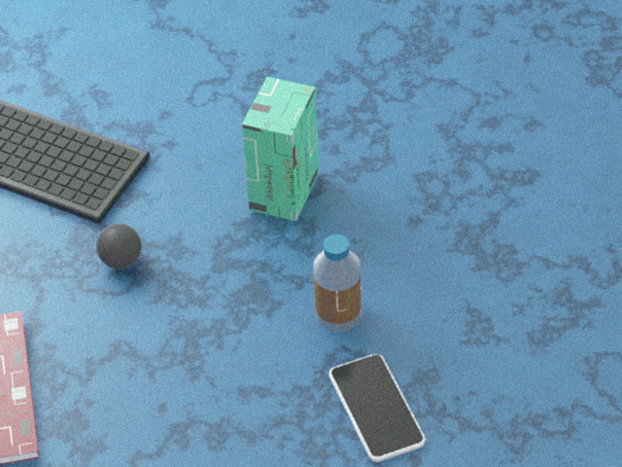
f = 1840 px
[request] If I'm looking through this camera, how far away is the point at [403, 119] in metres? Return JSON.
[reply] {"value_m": 2.46}
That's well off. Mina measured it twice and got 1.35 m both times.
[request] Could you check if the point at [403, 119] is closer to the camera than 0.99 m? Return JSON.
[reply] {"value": false}
